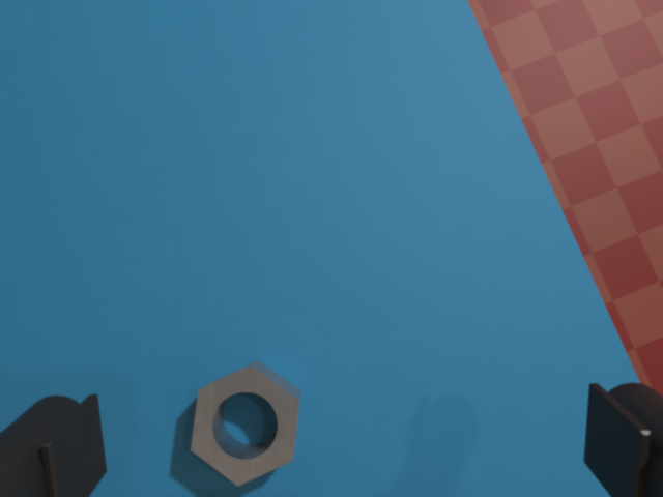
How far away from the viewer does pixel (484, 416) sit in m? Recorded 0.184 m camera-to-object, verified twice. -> 0.184
